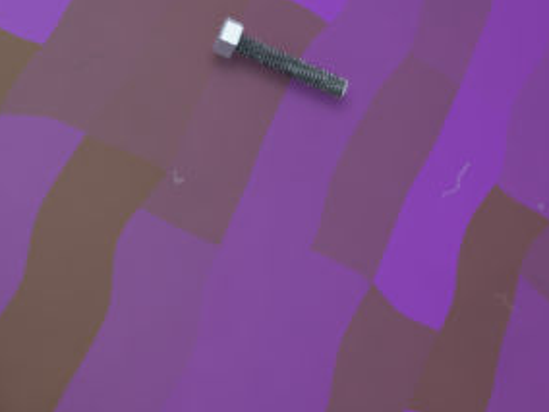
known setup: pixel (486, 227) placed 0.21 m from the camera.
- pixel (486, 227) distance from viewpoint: 0.21 m
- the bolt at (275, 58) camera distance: 0.195 m
